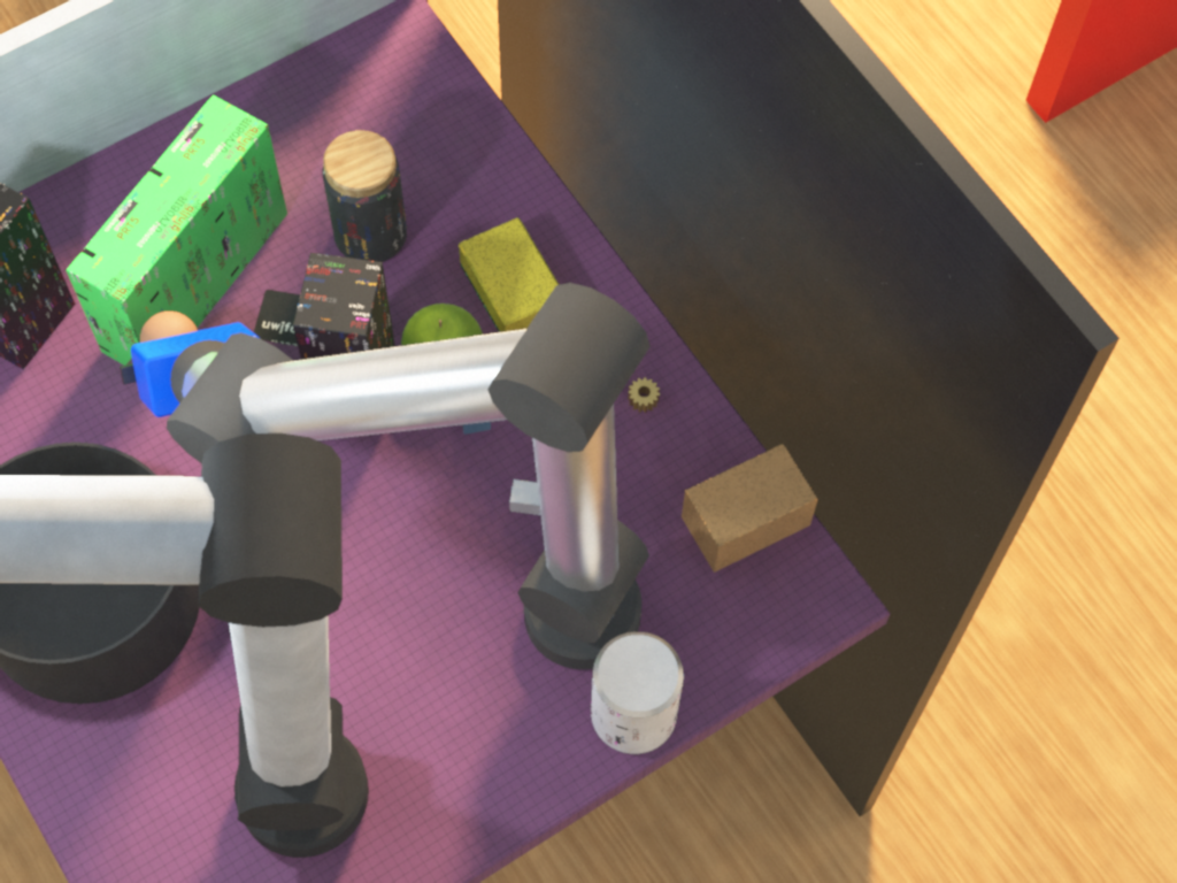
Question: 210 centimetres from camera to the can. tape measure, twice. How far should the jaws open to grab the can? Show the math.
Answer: Depth ≈ 210.0 cm (from the question)
Edge pixels: (592, 690), (680, 696)
Size in pixels = √((680 - 592)² + (696 - 690)²) = 88 px
Focal length ≈ 2050 px
Real size = depth · size in pixels / focal length = 210.0 · 88 / 2050 = 9.0 cm
